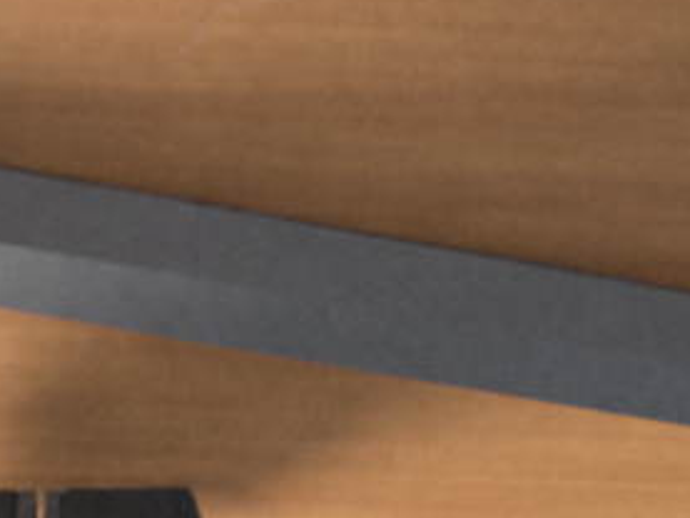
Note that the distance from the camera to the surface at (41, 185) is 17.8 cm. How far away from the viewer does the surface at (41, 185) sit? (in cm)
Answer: 17.8 cm
